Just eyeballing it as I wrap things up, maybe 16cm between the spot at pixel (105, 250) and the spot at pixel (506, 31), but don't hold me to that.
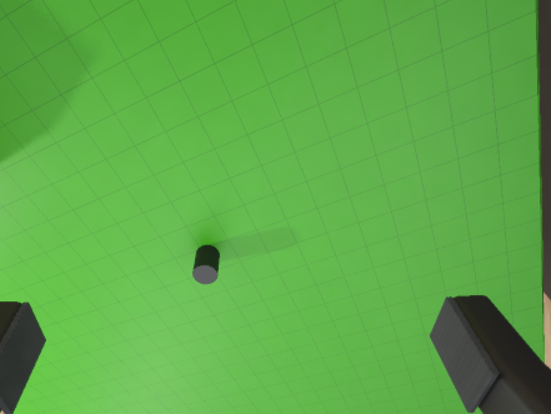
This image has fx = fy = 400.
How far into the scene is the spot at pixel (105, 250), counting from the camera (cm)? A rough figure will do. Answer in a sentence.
The range from the camera to the spot at pixel (105, 250) is 27cm.
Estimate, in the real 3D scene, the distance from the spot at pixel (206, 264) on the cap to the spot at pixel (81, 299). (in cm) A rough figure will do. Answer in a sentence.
Taking depth into account, the spot at pixel (206, 264) on the cap and the spot at pixel (81, 299) are 12cm apart.
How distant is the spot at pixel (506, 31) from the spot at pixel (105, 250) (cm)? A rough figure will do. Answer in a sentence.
Between the spot at pixel (105, 250) and the spot at pixel (506, 31), the distance is 27cm.
